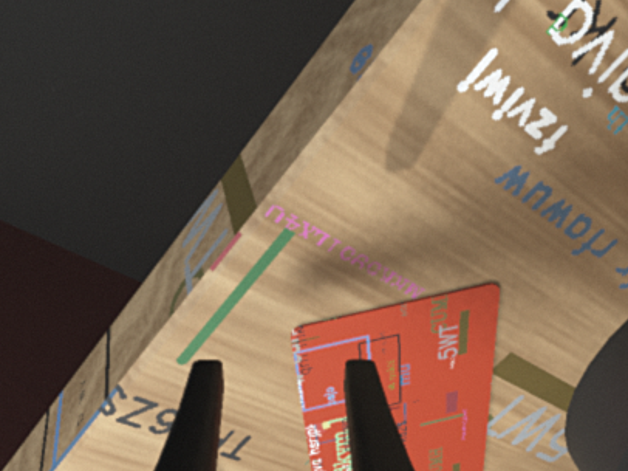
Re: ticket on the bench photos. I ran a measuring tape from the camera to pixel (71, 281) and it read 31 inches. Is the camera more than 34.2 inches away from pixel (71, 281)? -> Nope.
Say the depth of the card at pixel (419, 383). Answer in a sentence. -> Along the camera's viewing axis, the card at pixel (419, 383) is 6.2 inches out.
